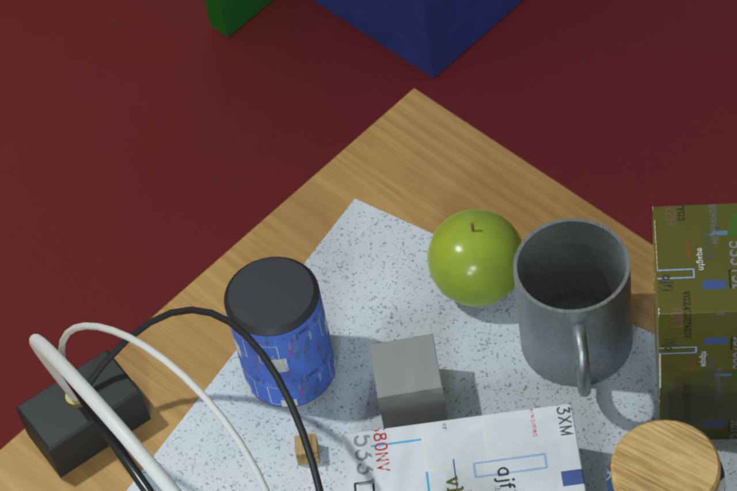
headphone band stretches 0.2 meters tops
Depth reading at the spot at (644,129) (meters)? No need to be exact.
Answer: About 2.8 meters
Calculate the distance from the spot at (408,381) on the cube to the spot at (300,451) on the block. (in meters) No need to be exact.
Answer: About 0.1 meters
